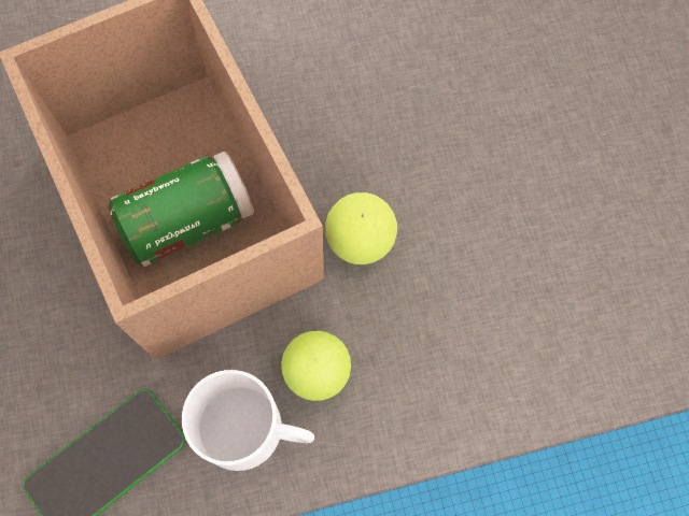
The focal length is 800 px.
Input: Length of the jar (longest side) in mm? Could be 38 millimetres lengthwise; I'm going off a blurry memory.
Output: around 134 millimetres
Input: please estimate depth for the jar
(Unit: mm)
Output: Looks like 820 millimetres.
